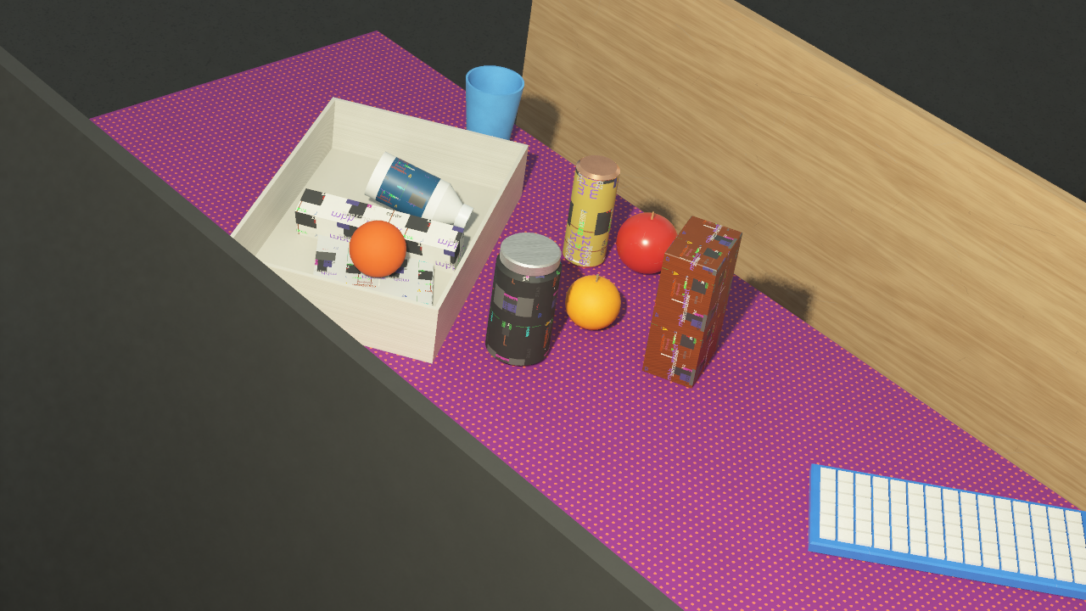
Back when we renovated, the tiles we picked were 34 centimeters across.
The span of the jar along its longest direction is 15 centimeters.
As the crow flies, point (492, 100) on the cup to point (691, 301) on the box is 49 centimeters.
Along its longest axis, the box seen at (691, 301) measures 19 centimeters.
